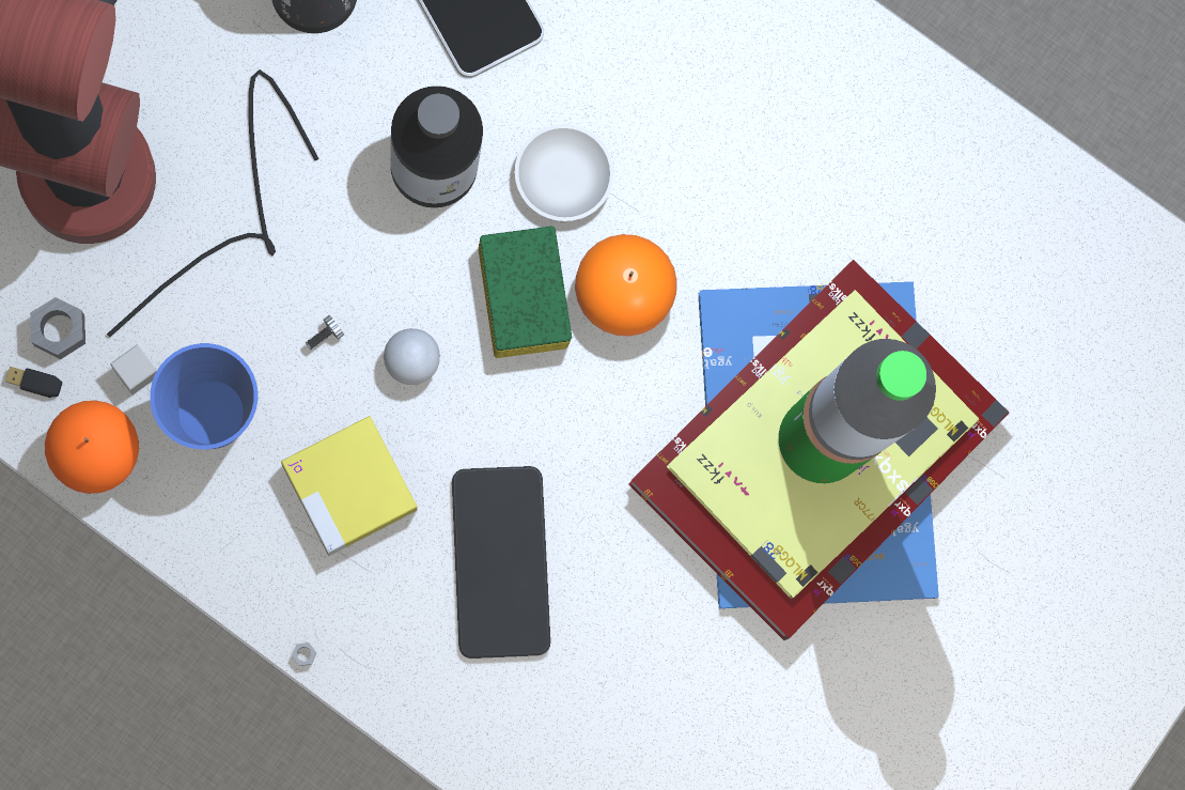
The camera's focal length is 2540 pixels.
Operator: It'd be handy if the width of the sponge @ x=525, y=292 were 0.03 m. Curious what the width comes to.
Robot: The sponge @ x=525, y=292: about 0.06 m.
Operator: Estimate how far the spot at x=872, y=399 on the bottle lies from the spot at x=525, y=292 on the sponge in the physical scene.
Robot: My estimate is 0.36 m.
